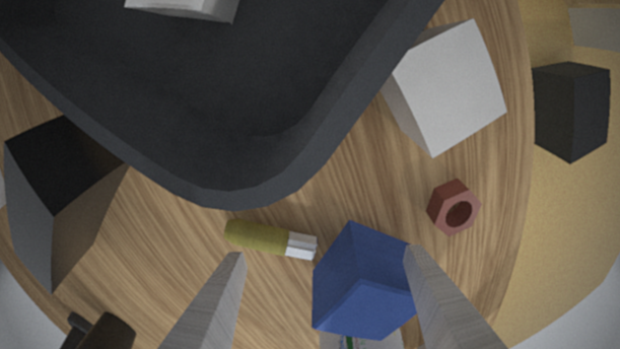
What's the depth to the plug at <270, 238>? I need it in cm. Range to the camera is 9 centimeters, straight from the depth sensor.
9 cm
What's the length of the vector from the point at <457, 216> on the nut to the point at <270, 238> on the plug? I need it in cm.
~7.6 cm
